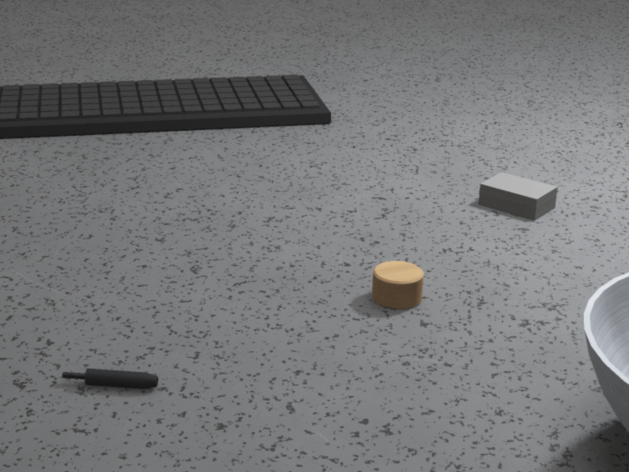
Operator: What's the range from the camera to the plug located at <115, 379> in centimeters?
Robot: roughly 61.4 cm
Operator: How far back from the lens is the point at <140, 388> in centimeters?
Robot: roughly 61.5 cm
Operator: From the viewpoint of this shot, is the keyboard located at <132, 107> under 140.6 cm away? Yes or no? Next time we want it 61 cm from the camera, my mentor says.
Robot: yes
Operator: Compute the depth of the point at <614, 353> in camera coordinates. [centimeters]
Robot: roughly 59.2 cm
